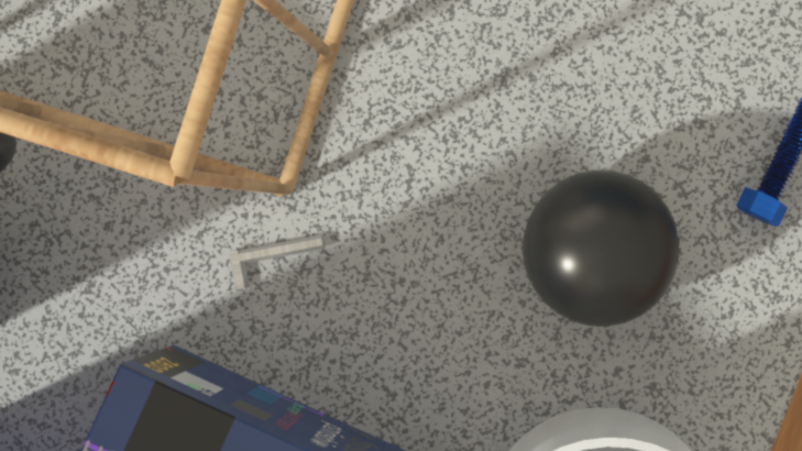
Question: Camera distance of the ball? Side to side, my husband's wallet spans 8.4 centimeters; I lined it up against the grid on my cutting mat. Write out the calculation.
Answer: True size ≈ 5.5 cm
Edges: (525, 263), (677, 232)
Size in the image = √((677 - 525)² + (263 - 232)²) = 155 px
Focal length ≈ 1540 px
Distance from the camera = focal length · true size / size in the image = 1540 · 5.5 / 155 = 54.6 cm
